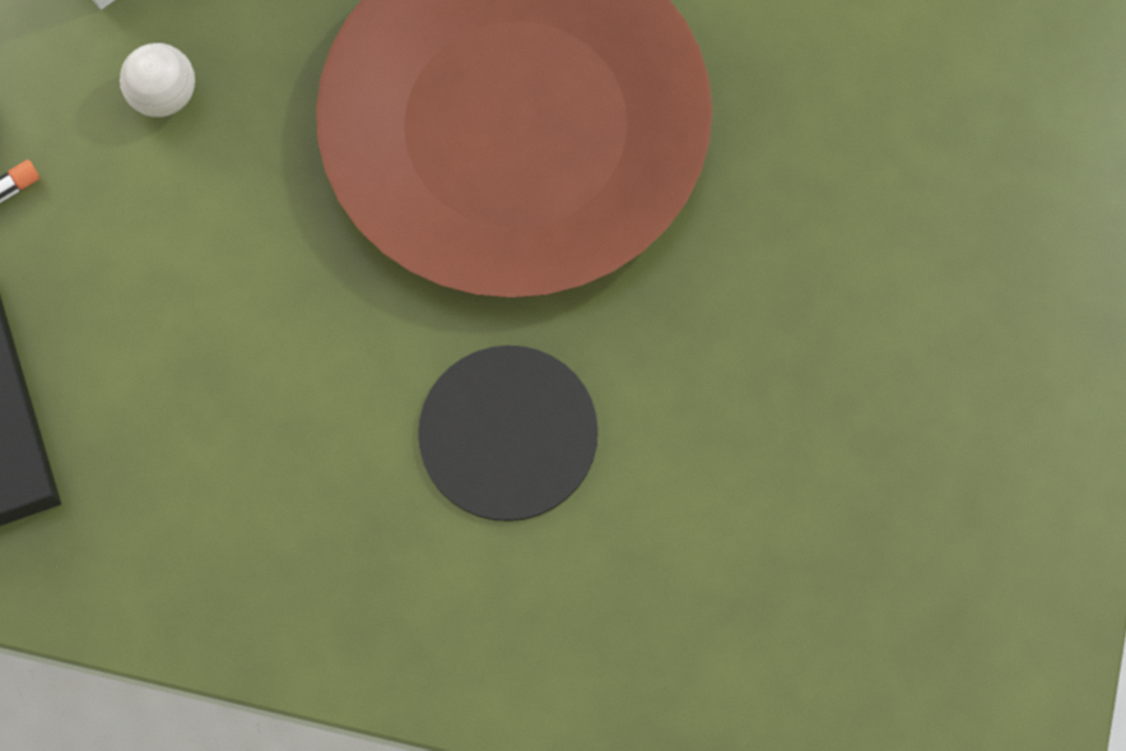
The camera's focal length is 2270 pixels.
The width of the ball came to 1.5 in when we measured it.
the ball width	1.5 in
